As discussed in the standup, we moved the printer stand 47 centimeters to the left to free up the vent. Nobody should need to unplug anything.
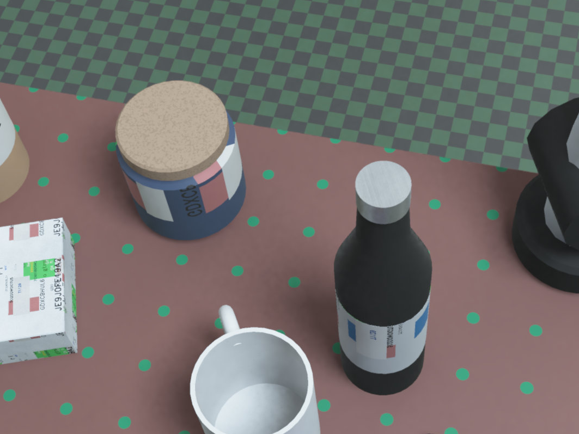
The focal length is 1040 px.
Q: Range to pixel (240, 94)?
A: 166.7 centimeters
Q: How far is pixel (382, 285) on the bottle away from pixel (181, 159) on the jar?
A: 20.1 centimeters
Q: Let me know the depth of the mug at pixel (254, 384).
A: 74.4 centimeters
